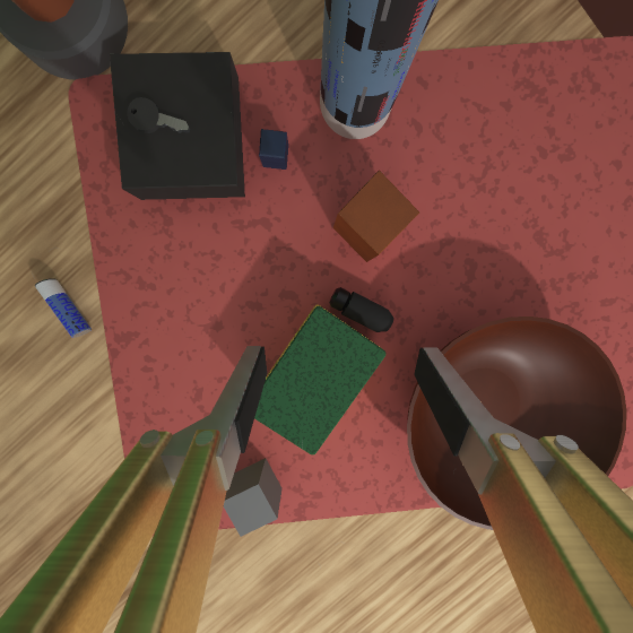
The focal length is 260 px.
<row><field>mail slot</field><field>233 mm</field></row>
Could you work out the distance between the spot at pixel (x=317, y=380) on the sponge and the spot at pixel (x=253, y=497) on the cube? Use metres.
About 0.11 m
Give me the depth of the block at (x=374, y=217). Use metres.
About 0.181 m
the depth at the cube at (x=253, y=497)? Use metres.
About 0.204 m
